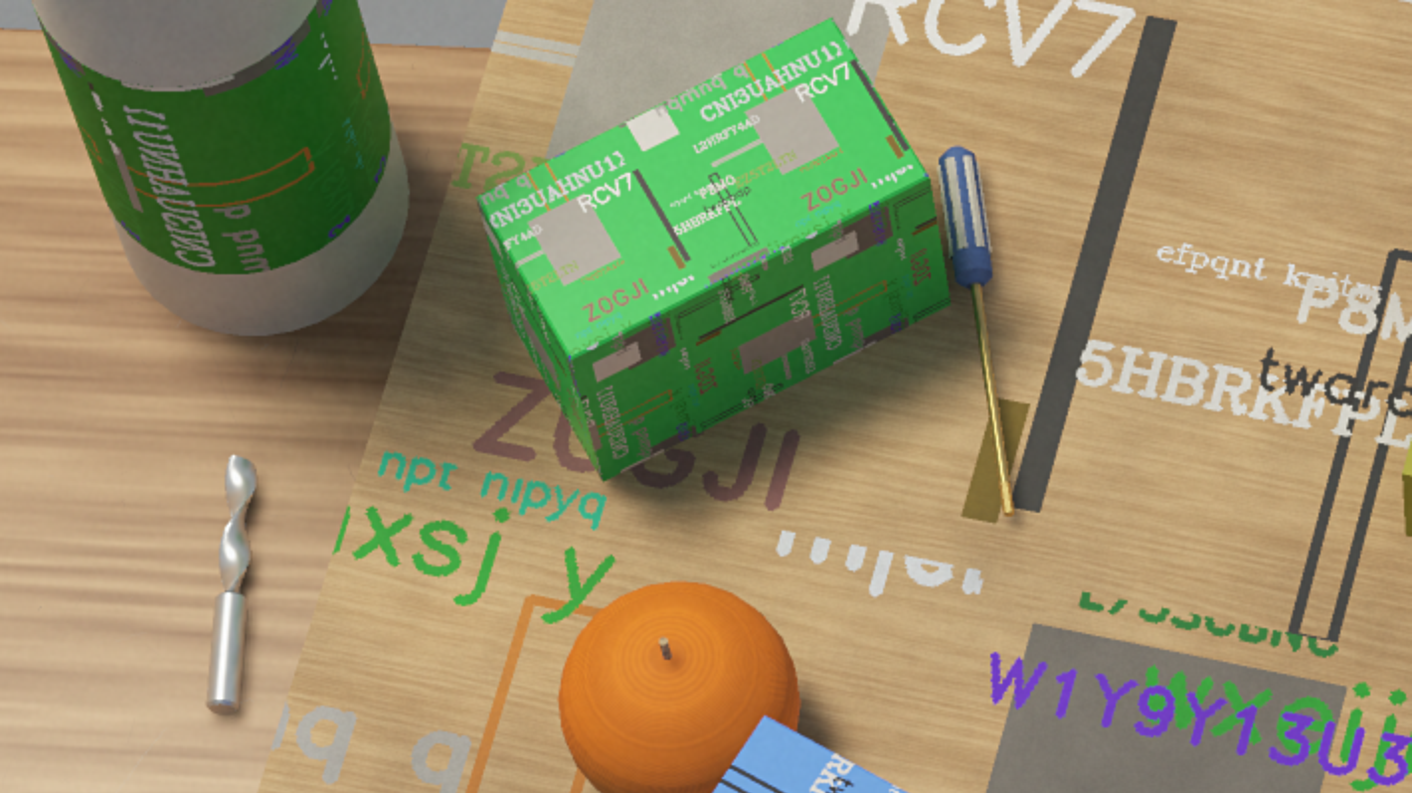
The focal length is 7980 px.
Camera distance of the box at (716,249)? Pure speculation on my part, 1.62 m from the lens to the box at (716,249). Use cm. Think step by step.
Real span ≈ 13.0 cm
Endpoints: (526, 346), (911, 151)
Span in pixels = √((911 − 526)² + (346 − 151)²) = 432 px
Distance = focal length × real span ÷ span in pixels = 7980 × 13.0 ÷ 432 = 240.1 cm
